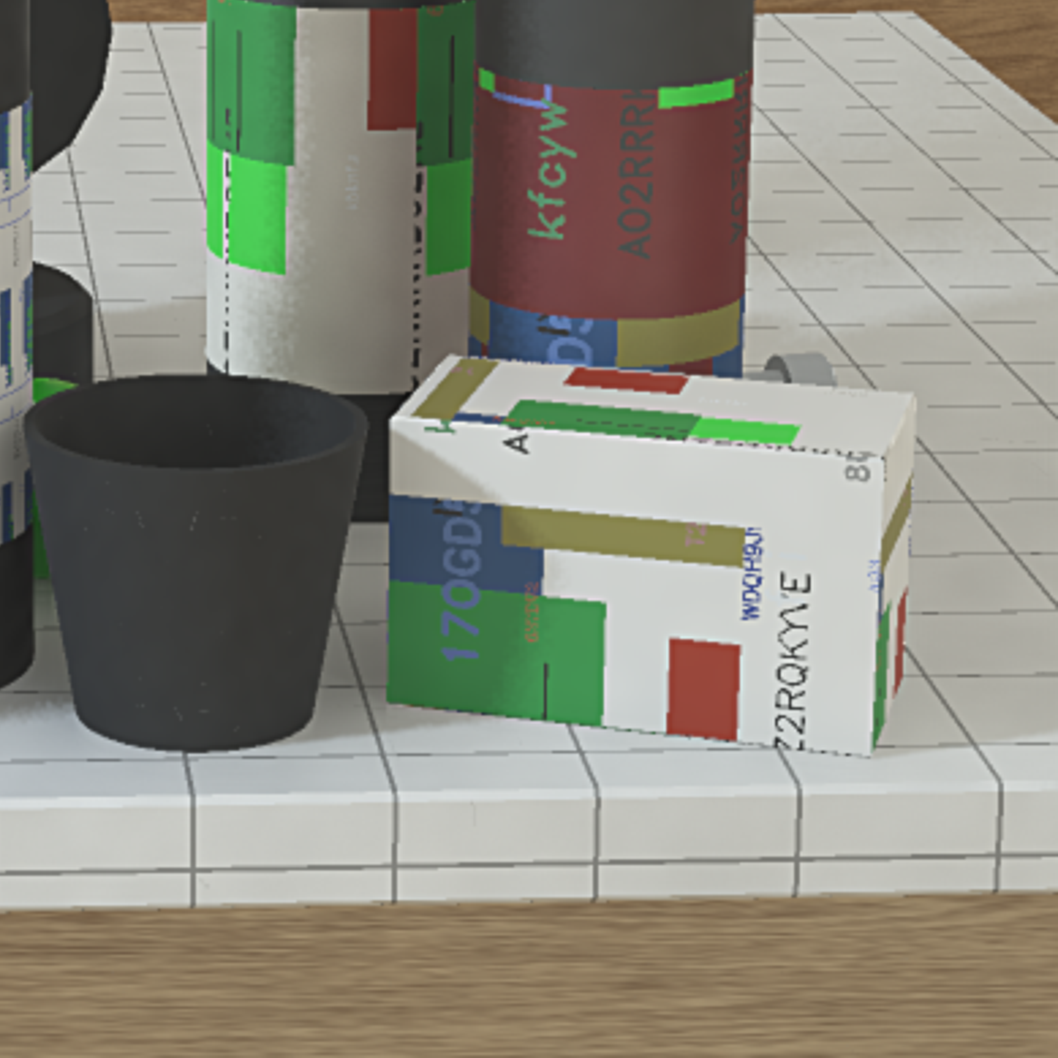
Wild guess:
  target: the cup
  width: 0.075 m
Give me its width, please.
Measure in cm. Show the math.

Depth: about 104.2 cm
Endpoints: (50, 562), (341, 562)
Size in pixels = 341 - 50 = 291 px
Focal length: about 4120 px
Physical size = depth * size in pixels / focal length = 104.2 * 291 / 4120 = 7.4 cm
